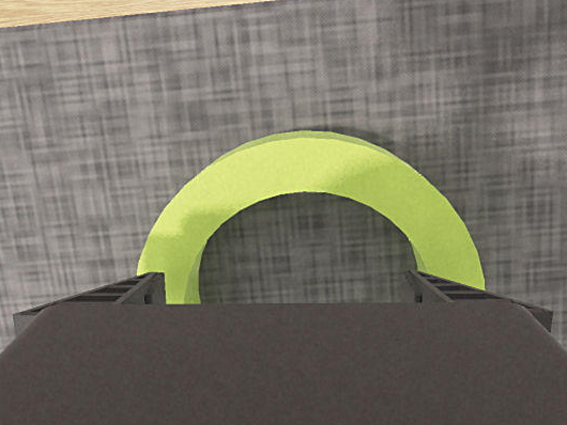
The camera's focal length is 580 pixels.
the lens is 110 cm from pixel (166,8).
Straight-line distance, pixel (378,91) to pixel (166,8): 101 cm.
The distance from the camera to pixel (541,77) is 18.5 cm.
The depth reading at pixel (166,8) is 110 cm.
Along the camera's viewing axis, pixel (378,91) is 18.8 cm out.
